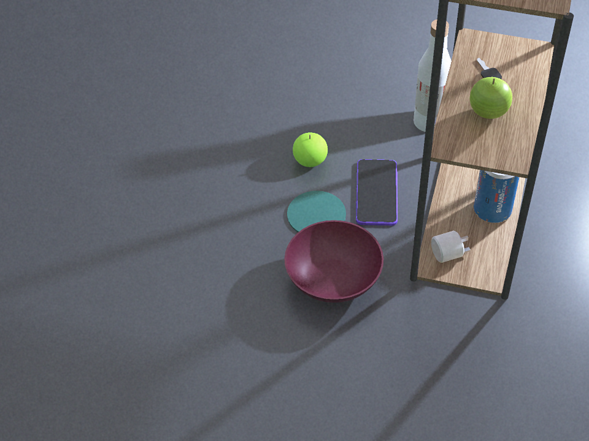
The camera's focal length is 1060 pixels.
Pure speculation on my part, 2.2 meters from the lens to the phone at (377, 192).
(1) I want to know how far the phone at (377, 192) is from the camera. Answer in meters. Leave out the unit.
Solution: 1.85
